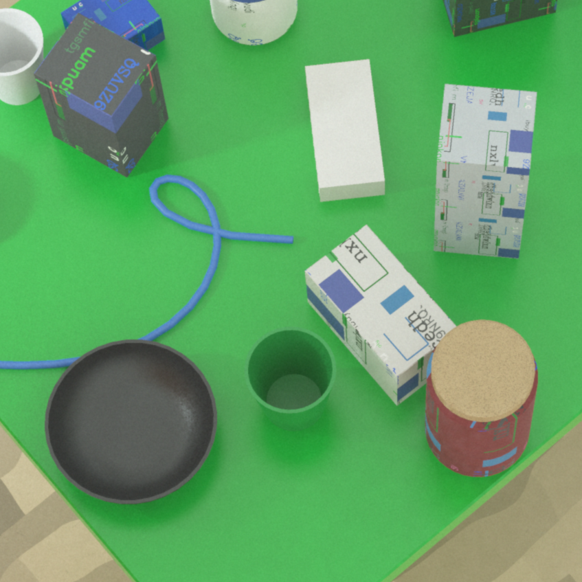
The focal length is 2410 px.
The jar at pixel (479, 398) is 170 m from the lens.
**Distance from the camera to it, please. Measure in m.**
170 m can't be right. It looks like about 1.85 m.

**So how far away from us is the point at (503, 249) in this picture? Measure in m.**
2.04 m

